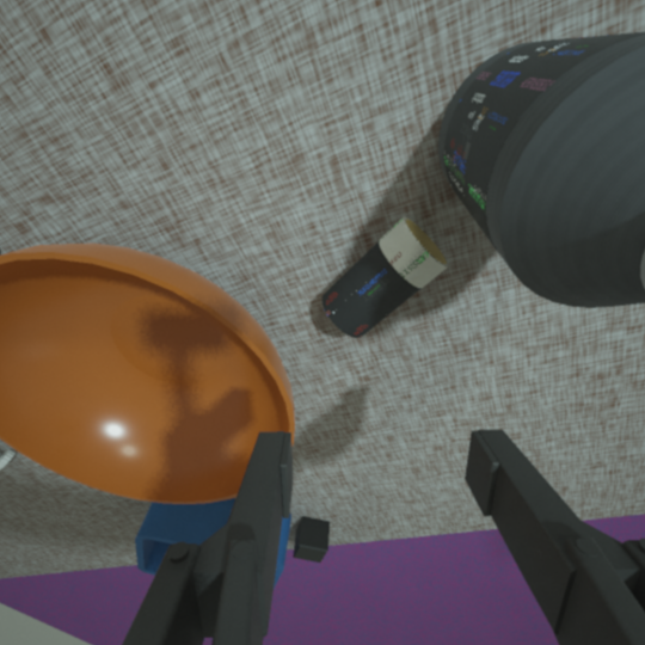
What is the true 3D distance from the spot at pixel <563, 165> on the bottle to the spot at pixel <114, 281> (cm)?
22.8 cm
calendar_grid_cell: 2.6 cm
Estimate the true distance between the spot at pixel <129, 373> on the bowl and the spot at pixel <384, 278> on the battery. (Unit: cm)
20.2 cm
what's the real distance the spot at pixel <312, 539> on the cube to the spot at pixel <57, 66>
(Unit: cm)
40 cm
